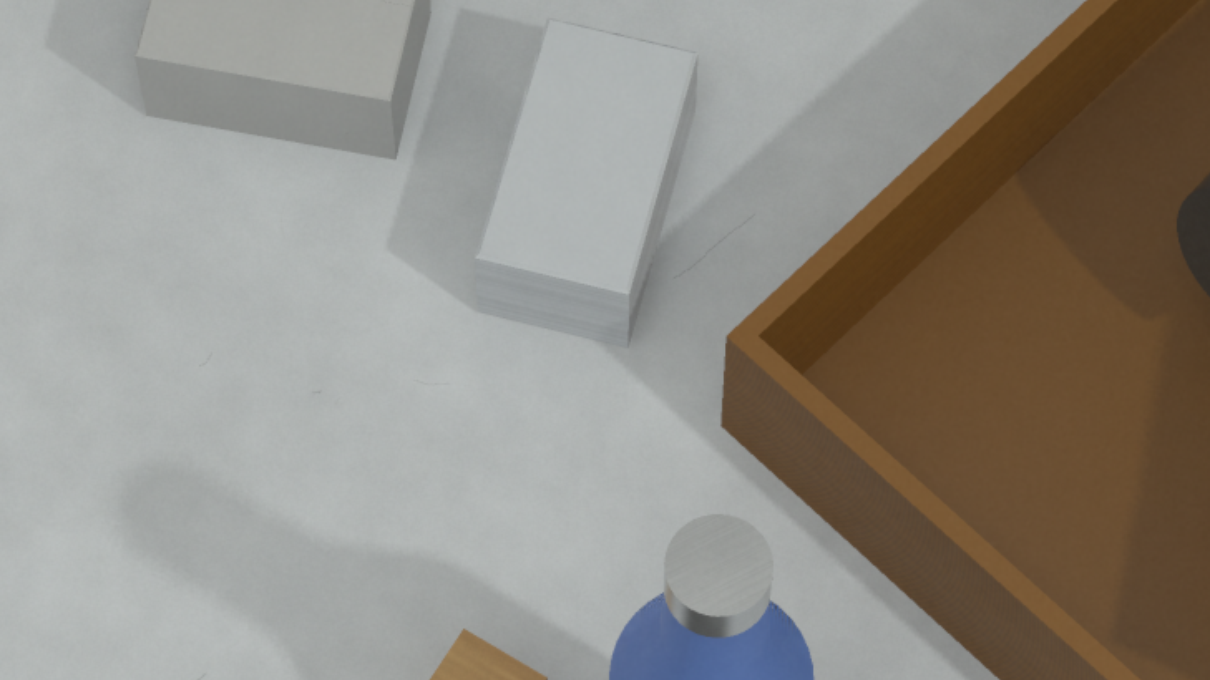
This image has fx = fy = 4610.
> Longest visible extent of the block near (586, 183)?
around 0.1 m
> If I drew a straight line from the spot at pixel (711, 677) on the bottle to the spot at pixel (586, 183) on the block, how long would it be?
Close to 0.26 m.
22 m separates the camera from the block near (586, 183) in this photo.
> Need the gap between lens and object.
I think there's been a mix-up: it looks like 1.52 m, not 22 m.
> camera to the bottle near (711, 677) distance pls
1.3 m from the camera.
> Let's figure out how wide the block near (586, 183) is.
Somewhere near 0.06 m.
